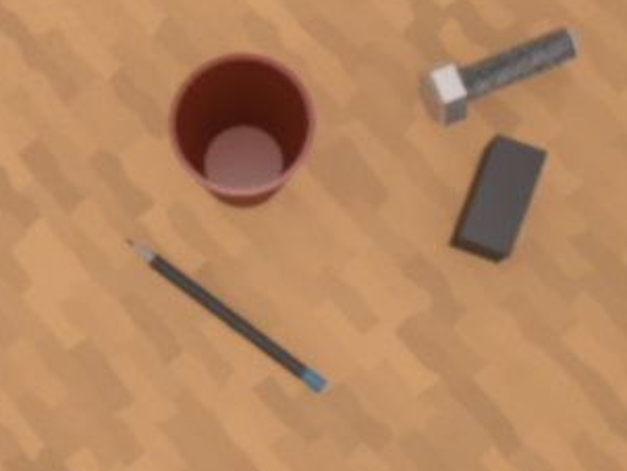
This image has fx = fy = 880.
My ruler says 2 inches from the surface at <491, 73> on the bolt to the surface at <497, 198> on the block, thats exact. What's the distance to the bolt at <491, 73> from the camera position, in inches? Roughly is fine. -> 14 inches
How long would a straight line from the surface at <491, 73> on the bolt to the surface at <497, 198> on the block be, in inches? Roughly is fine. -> 2 inches
